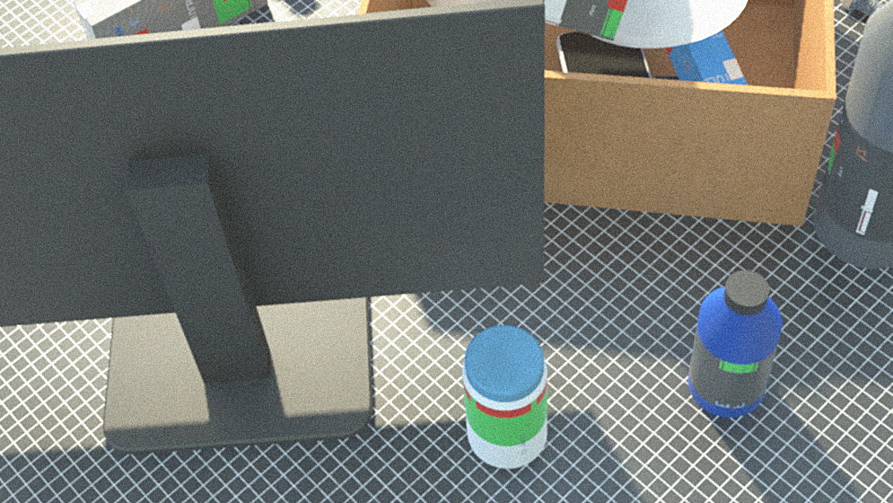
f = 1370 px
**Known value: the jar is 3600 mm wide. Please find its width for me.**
About 59 mm, going by the photo. Is 3600 mm a typo?

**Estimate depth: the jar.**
965 mm

